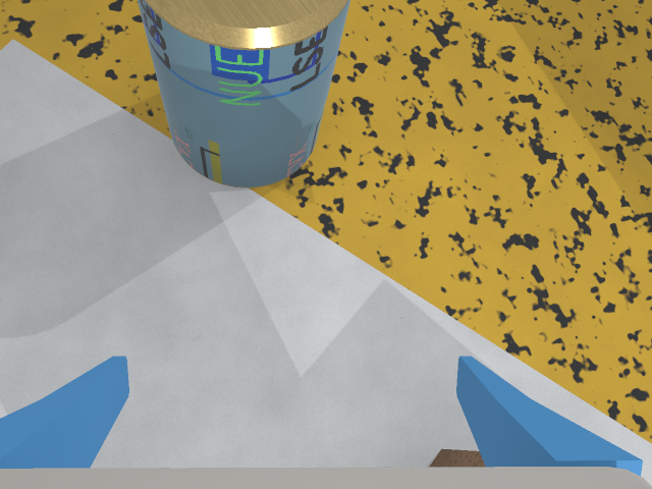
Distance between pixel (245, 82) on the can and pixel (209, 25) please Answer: 2.4cm
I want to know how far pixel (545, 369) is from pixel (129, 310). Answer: 19.3cm
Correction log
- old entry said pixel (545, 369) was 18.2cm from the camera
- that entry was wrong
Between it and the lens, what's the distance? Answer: 26cm
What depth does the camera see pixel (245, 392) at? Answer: 23.8cm
